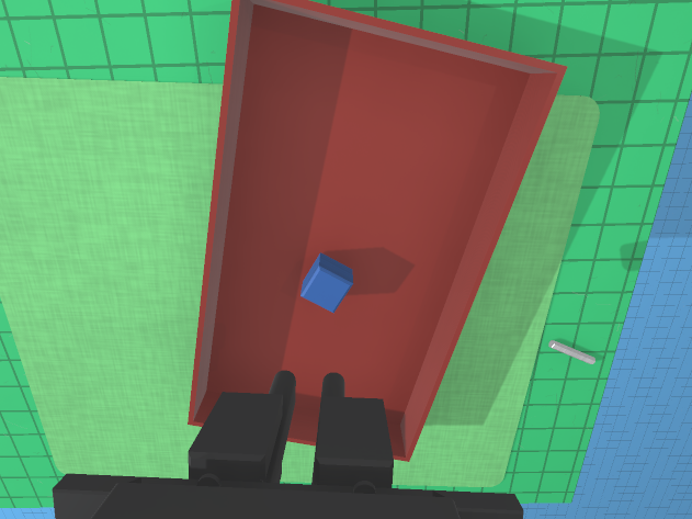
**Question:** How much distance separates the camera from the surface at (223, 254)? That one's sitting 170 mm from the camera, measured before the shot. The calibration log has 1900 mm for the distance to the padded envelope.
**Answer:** 170 mm

